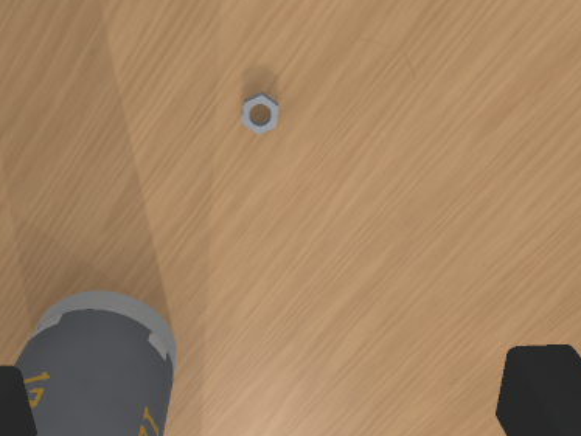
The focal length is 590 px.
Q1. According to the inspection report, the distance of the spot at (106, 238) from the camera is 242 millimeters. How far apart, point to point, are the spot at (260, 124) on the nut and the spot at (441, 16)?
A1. 76 millimeters

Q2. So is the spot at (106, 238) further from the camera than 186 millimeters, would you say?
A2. yes

